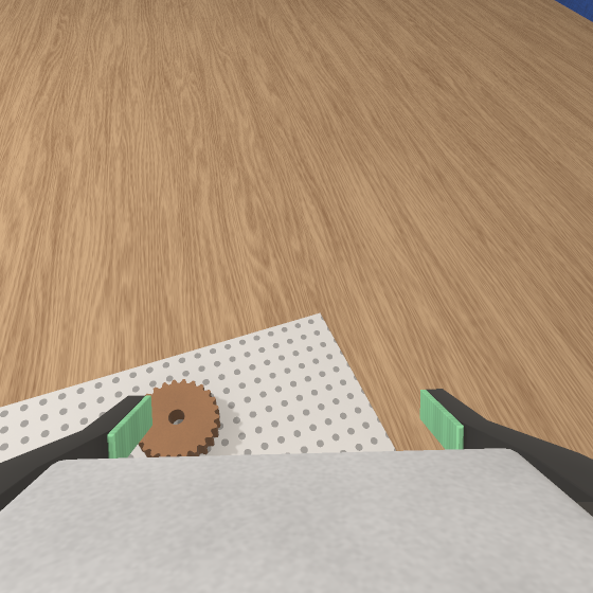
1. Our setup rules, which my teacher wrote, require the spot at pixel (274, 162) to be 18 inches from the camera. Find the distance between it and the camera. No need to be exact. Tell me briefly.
I'd estimate 16 inches.
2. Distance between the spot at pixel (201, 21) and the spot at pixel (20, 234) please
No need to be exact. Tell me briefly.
About 18 inches apart.
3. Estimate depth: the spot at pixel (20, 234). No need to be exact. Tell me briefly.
12 inches from the camera.
